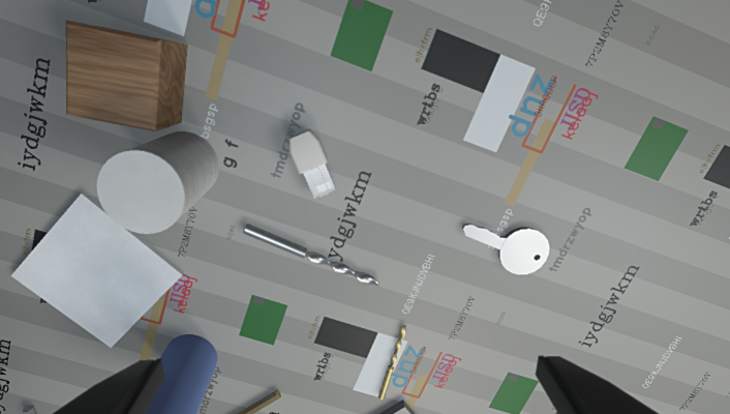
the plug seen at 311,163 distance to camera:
215 millimeters.
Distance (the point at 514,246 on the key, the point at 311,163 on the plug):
120 millimeters.
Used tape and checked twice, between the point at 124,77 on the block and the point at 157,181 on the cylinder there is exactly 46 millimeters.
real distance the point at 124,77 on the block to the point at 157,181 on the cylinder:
46 millimeters.
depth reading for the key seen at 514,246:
247 millimeters.
